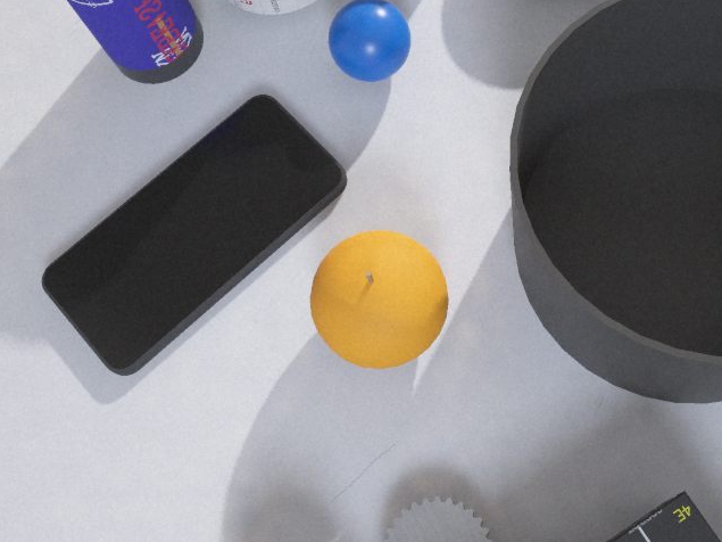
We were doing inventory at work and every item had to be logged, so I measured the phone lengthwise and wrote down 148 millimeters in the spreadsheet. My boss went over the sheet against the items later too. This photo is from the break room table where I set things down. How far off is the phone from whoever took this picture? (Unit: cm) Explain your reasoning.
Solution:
True size = 14.8 cm (given)
Endpoints: (77, 332), (307, 131)
Size in pixels = sqrt((307 - 77)**2 + (332 - 131)**2) = 305 px
Focal length ~ 970 px
Depth = focal length * true size / size in pixels = 970 * 14.8 / 305 = 47.1 cm
